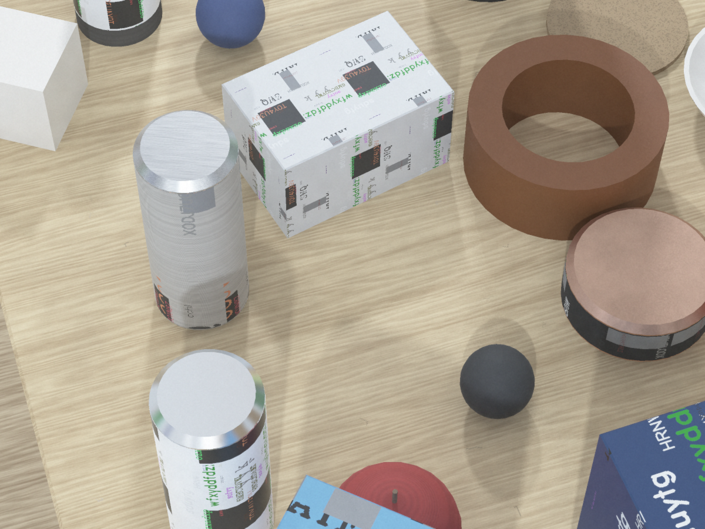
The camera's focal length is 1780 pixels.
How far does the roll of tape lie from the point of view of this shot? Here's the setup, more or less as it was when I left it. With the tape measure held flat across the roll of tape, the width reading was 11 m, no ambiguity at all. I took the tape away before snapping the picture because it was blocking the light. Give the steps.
11 m can't be right, so I'll go by the picture.
True size ≈ 11.2 cm
Opposite edges: (465, 126), (663, 148)
Size in the image = √((663 - 465)² + (148 - 126)²) = 199 px
Distance from the camera = focal length × true size / size in the image = 1780 × 11.2 / 199 = 100.2 cm
